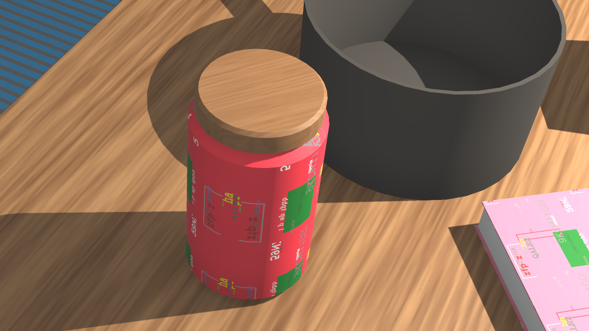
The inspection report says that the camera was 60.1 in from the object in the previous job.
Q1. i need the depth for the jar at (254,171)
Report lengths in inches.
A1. approx. 19.2 in

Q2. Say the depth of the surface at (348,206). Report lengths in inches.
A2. approx. 24.8 in

